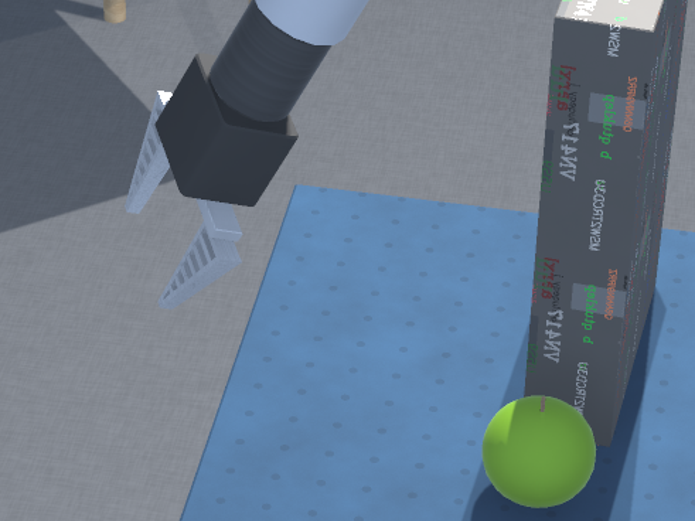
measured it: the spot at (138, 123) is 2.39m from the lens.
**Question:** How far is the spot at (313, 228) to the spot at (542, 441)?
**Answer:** 0.25m.

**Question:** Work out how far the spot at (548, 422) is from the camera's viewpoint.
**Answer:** 1.19m.

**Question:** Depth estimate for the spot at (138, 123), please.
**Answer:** 2.39m.

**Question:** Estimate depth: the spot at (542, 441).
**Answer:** 1.19m.

